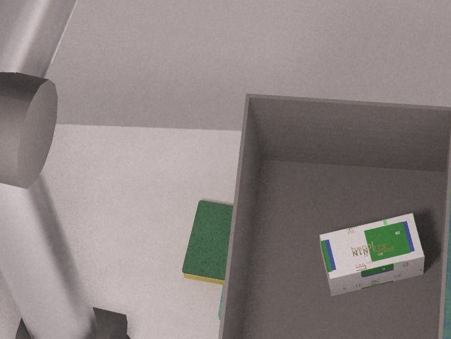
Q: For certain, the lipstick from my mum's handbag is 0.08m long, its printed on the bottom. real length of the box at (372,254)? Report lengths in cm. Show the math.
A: Depth ≈ 208.9 cm
Endpoints: (324, 265), (420, 242)
Apparent size = sqrt((420 - 324)^2 + (265 - 242)^2) = 99 px
Focal length ≈ 1640 px
True size = depth * apparent size / focal length = 208.9 * 99 / 1640 = 12.6 cm
